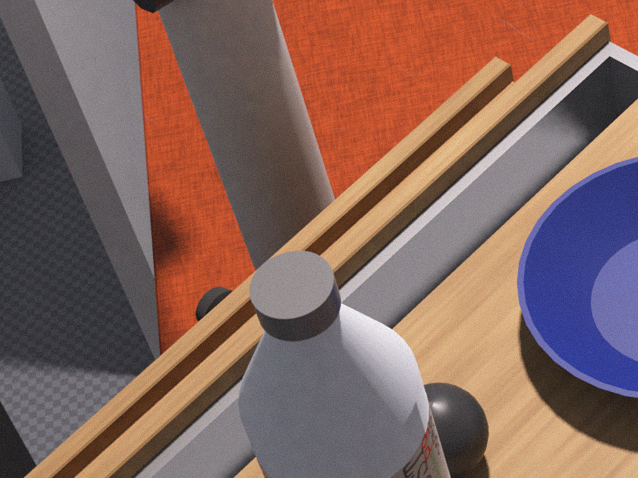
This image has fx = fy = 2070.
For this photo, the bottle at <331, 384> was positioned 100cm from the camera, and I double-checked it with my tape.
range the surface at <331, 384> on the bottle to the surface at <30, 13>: 188.6cm
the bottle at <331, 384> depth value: 100cm
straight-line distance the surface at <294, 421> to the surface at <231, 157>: 65.1cm
